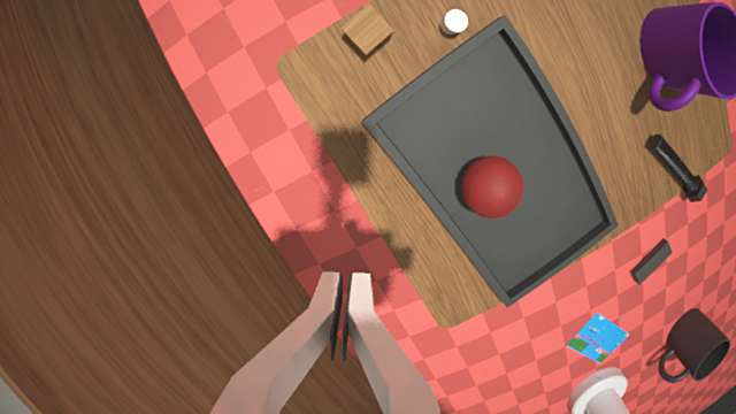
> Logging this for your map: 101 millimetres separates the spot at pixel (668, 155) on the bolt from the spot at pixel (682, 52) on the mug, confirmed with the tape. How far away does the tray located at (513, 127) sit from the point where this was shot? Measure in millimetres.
approx. 254 millimetres
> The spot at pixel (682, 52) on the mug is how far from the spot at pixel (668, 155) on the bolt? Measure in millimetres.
101 millimetres
